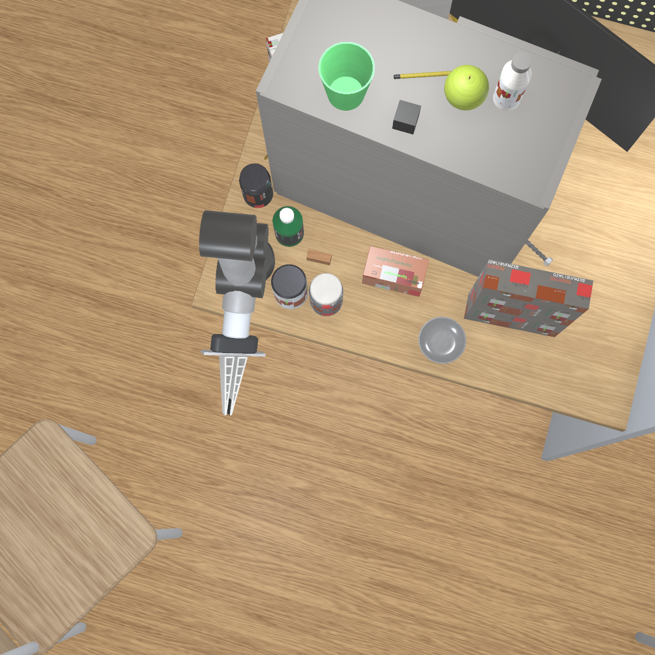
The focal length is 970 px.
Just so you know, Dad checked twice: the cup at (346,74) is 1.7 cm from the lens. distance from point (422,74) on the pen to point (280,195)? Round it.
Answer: Around 0.6 m
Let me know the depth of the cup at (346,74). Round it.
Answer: About 1.7 m, going by the photo. Is 1.7 cm a typo?
